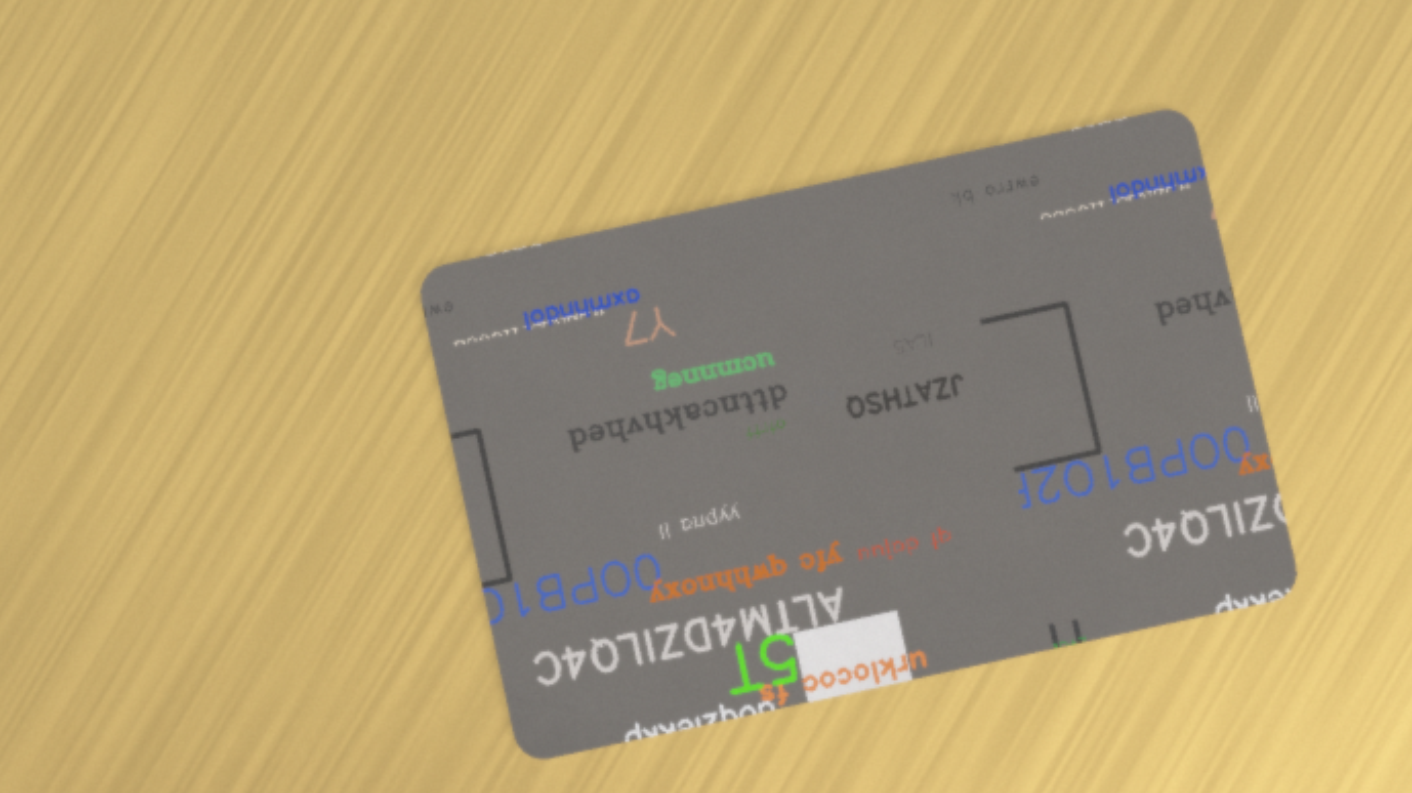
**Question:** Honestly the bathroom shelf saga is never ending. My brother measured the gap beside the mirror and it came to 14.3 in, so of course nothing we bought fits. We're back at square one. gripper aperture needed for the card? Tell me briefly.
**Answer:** The width across the card works out to 2.1 in.

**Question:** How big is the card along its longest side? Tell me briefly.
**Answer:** The overall length of the card works out to 3.4 in.

